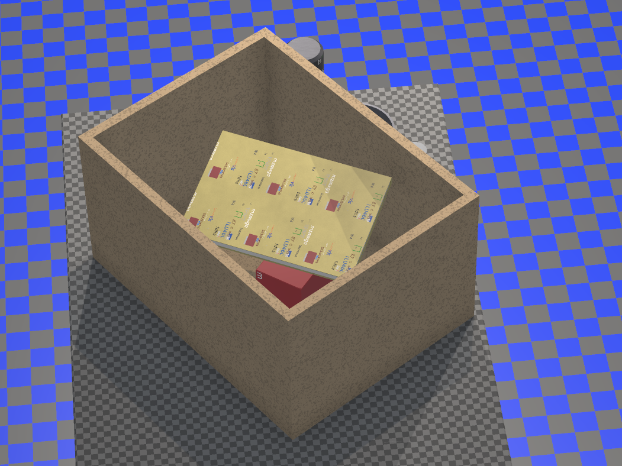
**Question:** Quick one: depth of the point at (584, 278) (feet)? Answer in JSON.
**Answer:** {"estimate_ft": 14.1}

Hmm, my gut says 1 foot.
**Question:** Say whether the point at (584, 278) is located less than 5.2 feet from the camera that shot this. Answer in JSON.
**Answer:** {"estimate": false}

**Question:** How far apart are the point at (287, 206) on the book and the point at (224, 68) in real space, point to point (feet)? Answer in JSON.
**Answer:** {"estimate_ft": 0.7}

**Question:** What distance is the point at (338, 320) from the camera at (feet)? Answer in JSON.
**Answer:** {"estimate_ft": 9.4}

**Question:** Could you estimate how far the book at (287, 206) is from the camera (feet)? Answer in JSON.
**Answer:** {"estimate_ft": 9.8}

